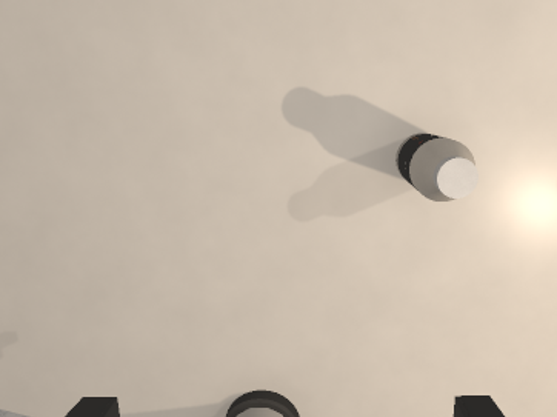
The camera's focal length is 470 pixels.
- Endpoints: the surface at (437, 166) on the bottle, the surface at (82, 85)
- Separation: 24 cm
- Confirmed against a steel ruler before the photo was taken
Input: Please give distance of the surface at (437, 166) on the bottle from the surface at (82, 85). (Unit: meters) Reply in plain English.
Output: Going straight from the surface at (437, 166) on the bottle to the surface at (82, 85) covers 0.24 metres.
